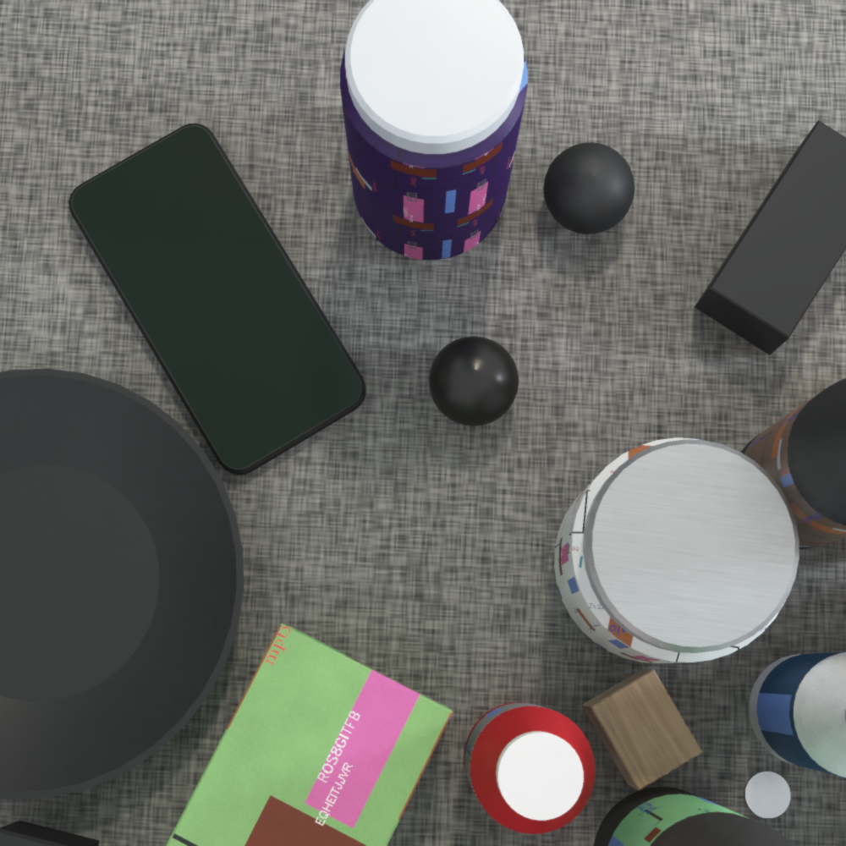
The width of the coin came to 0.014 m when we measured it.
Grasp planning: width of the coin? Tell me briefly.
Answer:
The physical width of the coin comes out to 0.014 m.
